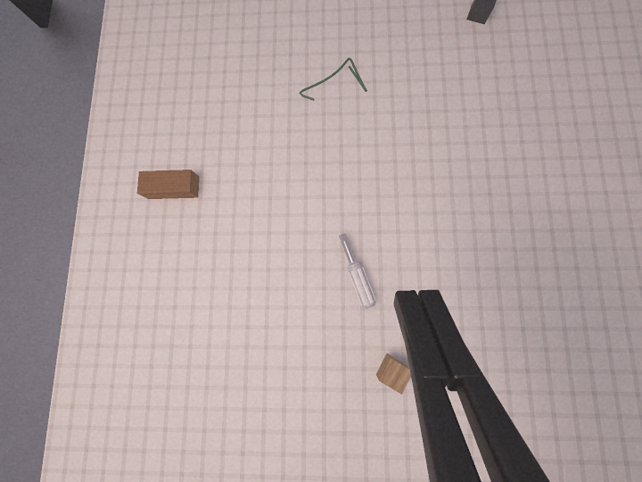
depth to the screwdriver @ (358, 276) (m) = 0.37
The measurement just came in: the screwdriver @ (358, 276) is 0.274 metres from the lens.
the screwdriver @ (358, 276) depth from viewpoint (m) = 0.274
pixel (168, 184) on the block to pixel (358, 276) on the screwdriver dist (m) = 0.205
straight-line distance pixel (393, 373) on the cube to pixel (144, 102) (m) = 0.378
